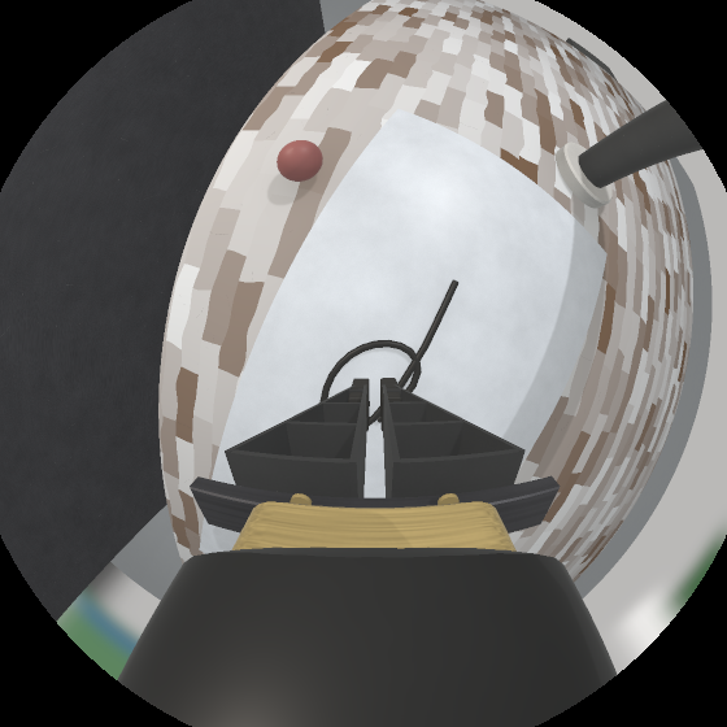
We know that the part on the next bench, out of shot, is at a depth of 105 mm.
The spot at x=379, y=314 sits 197 mm from the camera.
